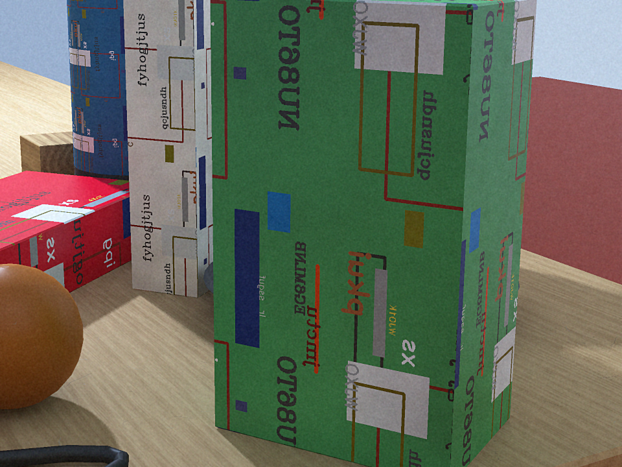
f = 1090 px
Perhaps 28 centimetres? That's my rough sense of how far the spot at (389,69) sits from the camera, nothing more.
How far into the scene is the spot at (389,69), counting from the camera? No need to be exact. ~35 centimetres.
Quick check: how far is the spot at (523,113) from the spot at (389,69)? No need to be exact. ~7 centimetres.
